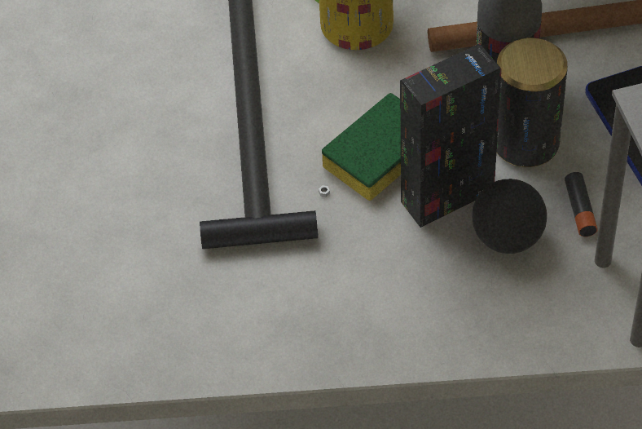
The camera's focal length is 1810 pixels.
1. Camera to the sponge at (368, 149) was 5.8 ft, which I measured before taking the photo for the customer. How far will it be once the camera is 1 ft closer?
4.8 ft
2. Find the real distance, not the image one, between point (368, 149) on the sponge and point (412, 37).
About 0.6 ft
